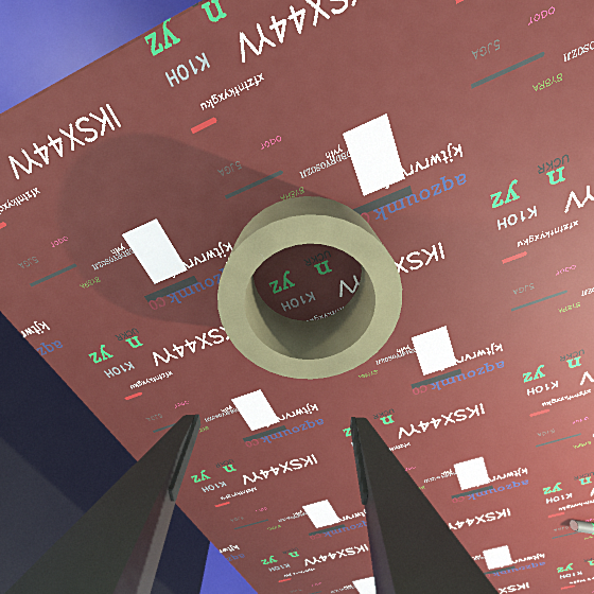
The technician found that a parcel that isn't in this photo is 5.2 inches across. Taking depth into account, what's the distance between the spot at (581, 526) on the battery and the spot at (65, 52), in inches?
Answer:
around 46.6 inches
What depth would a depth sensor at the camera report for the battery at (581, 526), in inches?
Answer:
around 14.6 inches
